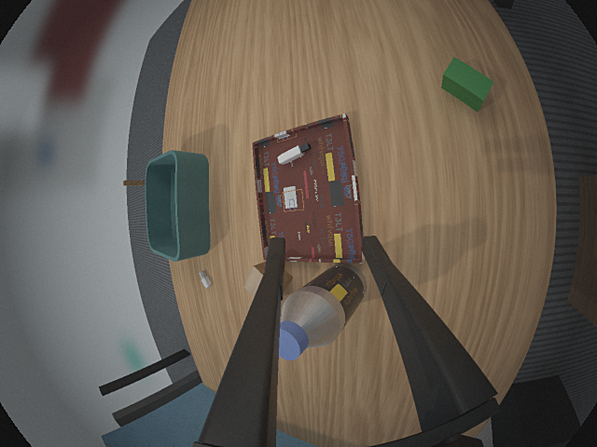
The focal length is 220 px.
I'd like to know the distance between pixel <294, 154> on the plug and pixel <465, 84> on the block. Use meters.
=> About 0.219 meters apart.
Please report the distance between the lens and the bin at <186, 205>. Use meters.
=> Looks like 0.341 meters.
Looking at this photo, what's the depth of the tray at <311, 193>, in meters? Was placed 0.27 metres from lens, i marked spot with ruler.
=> Depth: 0.27 meters.
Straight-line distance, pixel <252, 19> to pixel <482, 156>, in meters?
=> Straight line: 0.472 meters.
